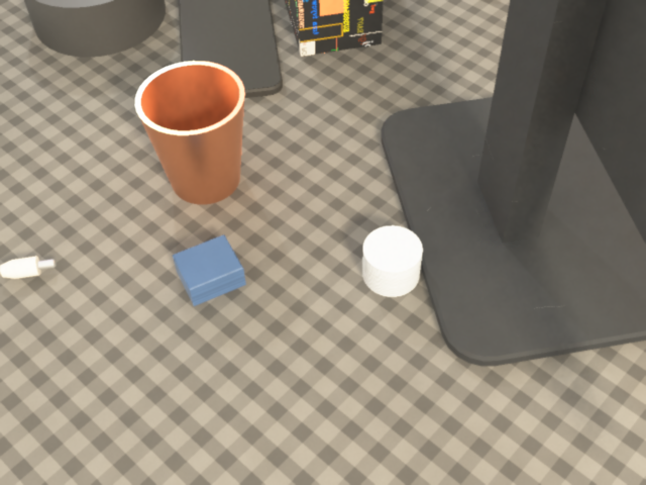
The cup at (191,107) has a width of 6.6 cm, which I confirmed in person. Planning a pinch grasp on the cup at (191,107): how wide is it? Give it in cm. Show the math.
Physical size = 6.6 cm (as stated)
Answer: 6.6 cm
